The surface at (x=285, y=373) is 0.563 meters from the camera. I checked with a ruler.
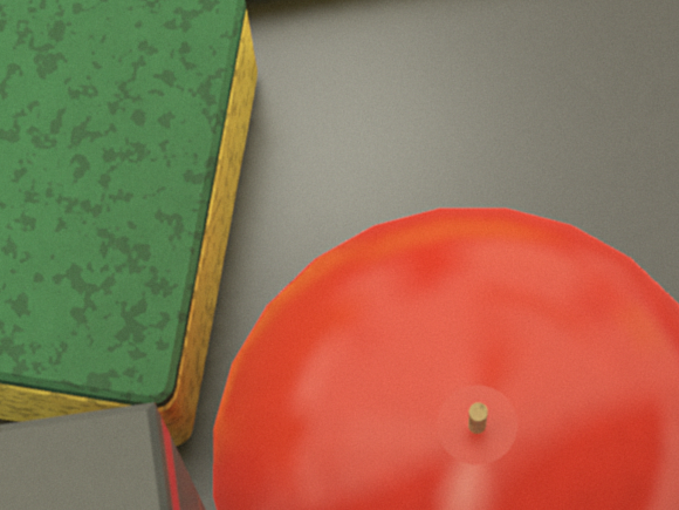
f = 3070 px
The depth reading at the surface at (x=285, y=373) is 0.563 meters.
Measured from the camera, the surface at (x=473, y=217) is 0.578 meters away.
